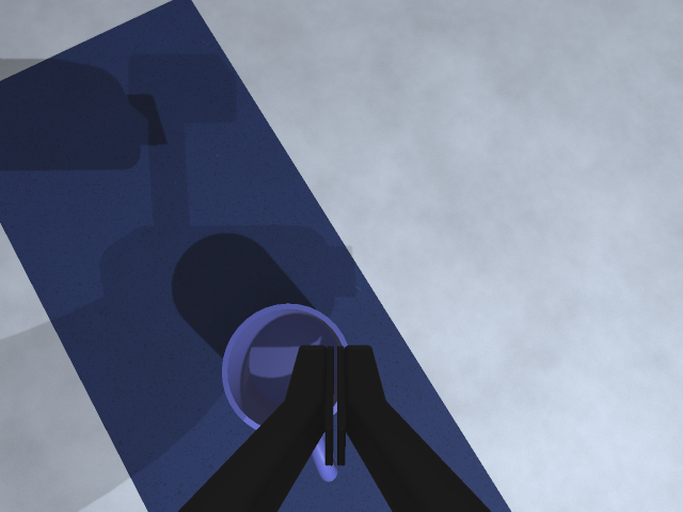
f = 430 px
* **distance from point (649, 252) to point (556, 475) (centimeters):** 18.9
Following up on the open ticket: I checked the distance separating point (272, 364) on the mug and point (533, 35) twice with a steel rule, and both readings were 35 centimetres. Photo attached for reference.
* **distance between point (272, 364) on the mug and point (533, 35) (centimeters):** 35
